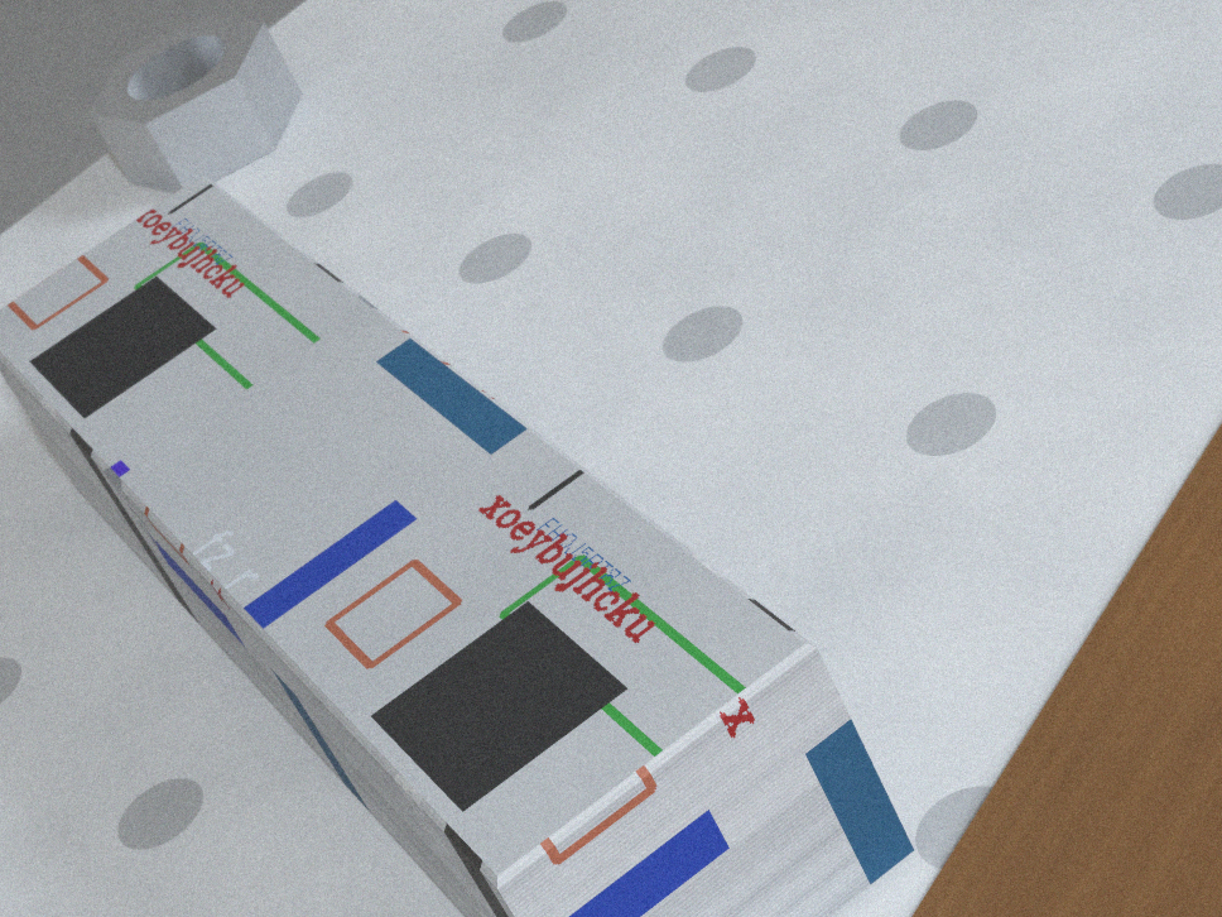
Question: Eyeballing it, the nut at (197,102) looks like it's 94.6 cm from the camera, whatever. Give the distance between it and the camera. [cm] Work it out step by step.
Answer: Actual size ≈ 3.6 cm
Opposite edges: (111, 150), (283, 59)
Size in the image = √((283 − 111)² + (150 − 59)²) = 195 px
Focal length ≈ 2920 px
Depth = focal length × actual size ÷ size in the image = 2920 × 3.6 ÷ 195 = 53.9 cm
